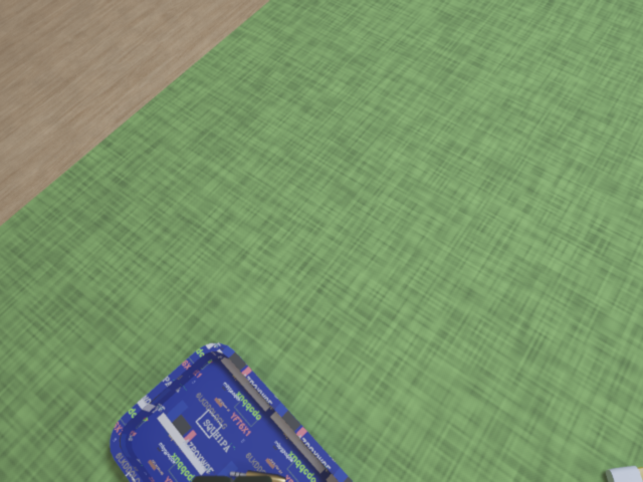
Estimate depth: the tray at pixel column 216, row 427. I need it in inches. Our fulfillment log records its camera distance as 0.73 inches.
I think there's been a mix-up: it looks like 15.9 inches, not 0.73 inches.
